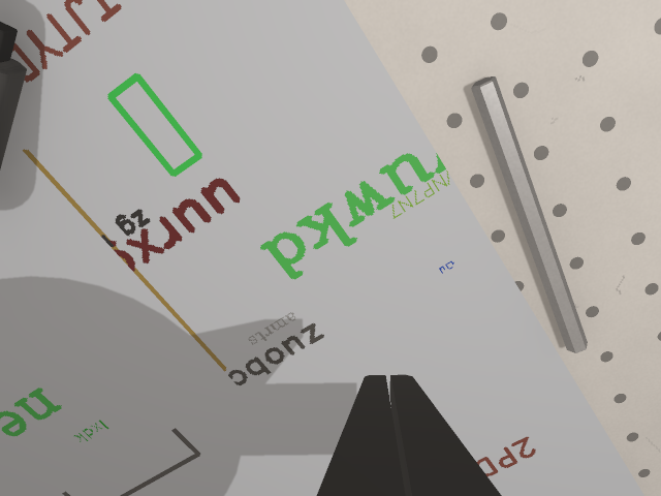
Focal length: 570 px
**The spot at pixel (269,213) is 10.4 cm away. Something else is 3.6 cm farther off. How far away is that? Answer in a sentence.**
That would be 14 cm.

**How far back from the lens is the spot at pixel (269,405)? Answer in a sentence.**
The depth of the spot at pixel (269,405) is 12.2 cm.

